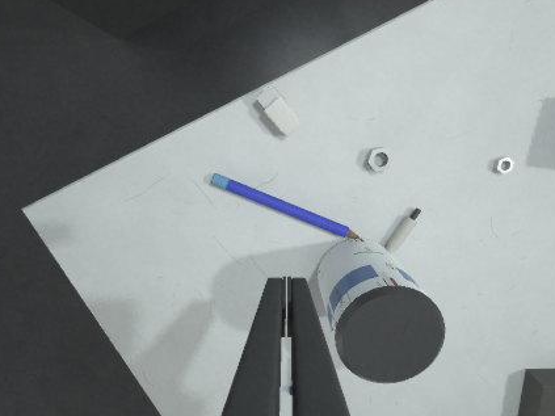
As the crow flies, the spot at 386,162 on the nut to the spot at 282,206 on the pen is 0.1 m.
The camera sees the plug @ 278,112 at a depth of 0.29 m.
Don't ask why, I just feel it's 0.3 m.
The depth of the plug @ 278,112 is 0.29 m.
